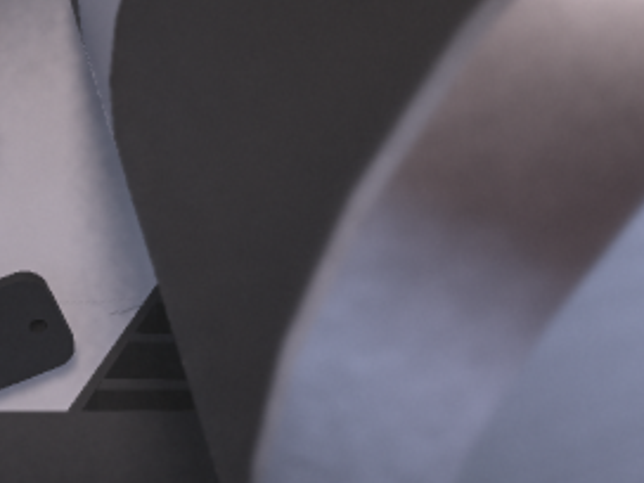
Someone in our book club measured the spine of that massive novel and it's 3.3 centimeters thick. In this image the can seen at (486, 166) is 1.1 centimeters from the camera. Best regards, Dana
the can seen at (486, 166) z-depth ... 1.1 centimeters
